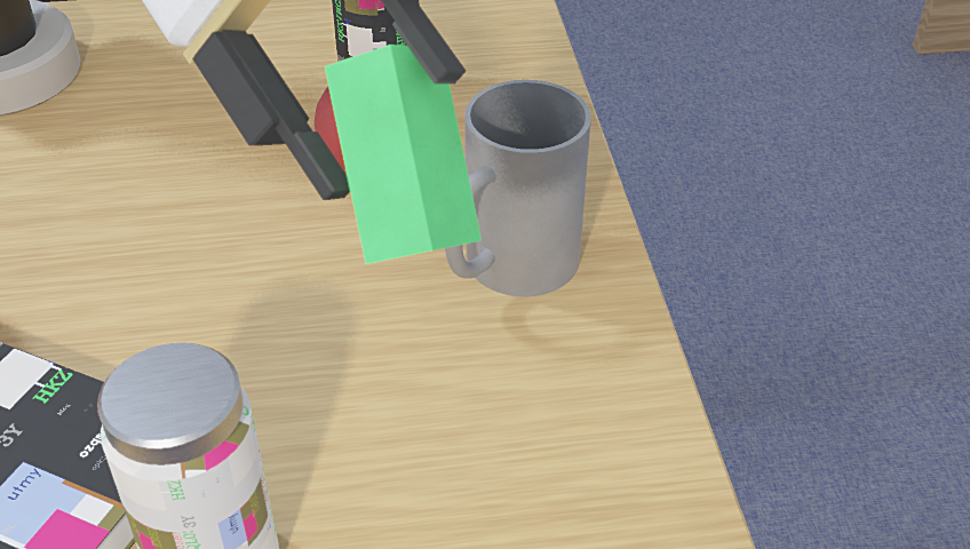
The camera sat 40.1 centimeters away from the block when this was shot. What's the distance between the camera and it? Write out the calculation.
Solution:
Depth = 40.1 cm, as given
There's nothing to calculate: the depth is 40.1 cm.
